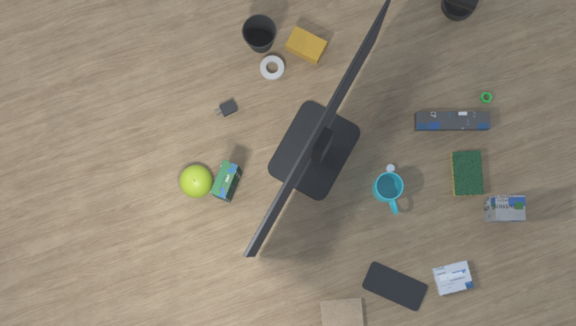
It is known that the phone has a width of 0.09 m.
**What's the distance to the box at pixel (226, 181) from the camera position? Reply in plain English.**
2.52 m from the camera.

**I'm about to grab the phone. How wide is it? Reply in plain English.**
The stated value is 0.09 m.

